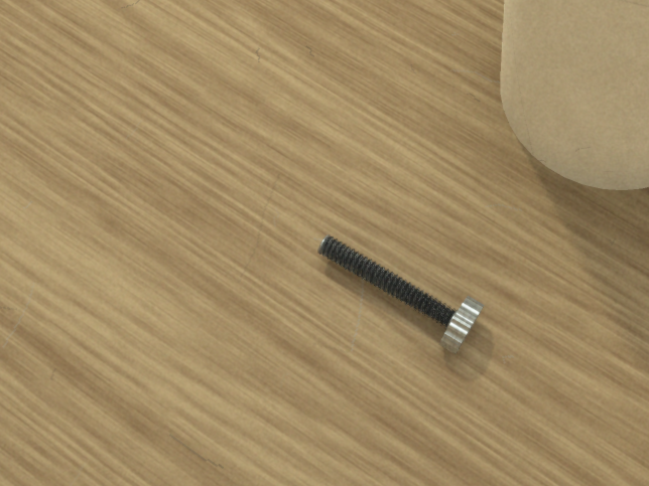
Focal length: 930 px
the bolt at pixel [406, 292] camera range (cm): 23.4
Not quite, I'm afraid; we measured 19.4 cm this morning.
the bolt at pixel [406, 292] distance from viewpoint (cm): 19.4
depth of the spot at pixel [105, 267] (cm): 20.5
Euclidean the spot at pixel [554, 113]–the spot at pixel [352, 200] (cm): 4.9
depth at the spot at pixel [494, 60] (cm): 22.3
